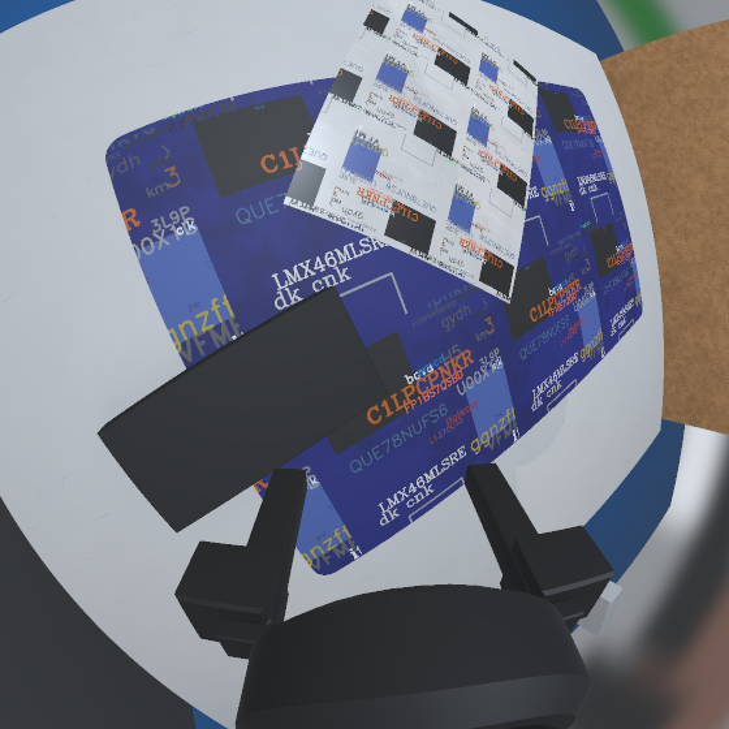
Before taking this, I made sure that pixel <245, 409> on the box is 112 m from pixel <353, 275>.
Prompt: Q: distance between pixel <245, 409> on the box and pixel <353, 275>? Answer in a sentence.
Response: 112 m can't be right. It looks like about 112 mm.

